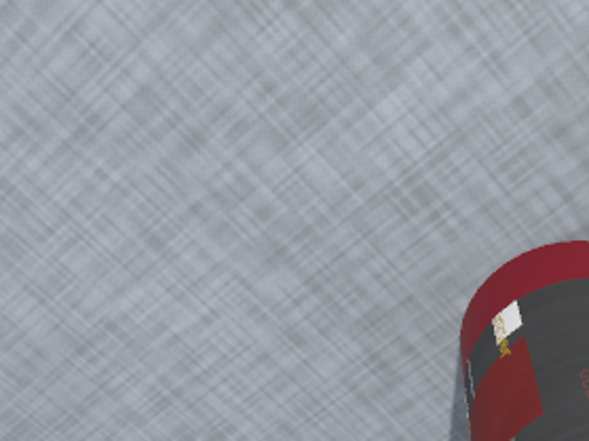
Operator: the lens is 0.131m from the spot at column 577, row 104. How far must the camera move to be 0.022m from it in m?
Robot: 0.109m
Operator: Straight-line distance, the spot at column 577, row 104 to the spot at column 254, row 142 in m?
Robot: 0.045m
